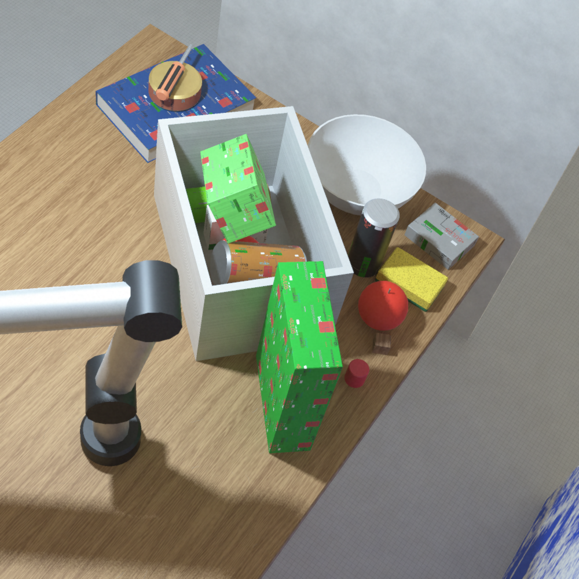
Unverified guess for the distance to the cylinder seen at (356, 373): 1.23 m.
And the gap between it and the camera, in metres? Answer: 1.4
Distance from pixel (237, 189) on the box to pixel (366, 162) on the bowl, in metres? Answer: 0.4
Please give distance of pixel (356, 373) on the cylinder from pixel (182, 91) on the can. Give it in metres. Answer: 0.54
